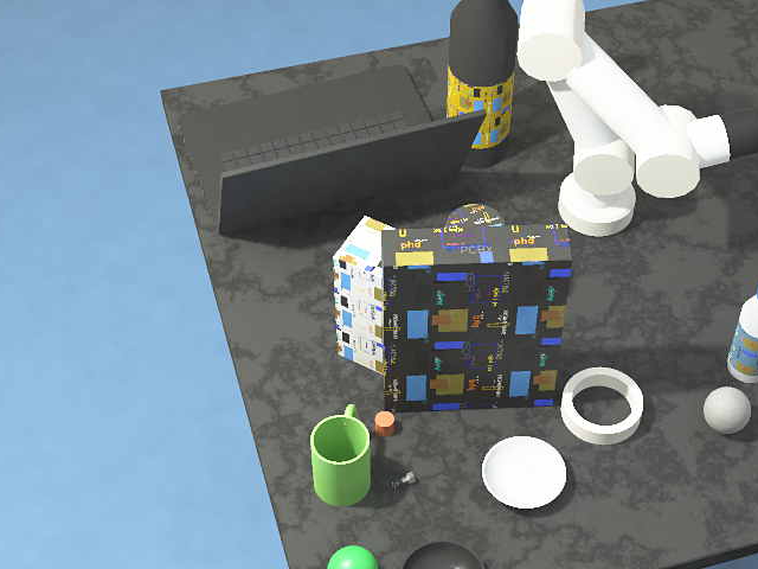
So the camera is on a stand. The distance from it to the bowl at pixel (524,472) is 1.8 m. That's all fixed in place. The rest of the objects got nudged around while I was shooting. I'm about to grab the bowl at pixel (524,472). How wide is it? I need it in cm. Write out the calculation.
Distance from the camera ≈ 180.0 cm (your figure)
Opposite edges: (482, 472), (565, 472)
Apparent span = 565 - 482 = 83 px
Focal length ≈ 1530 px
True span = distance from the camera × apparent span / focal length = 180.0 × 83 / 1530 = 9.8 cm
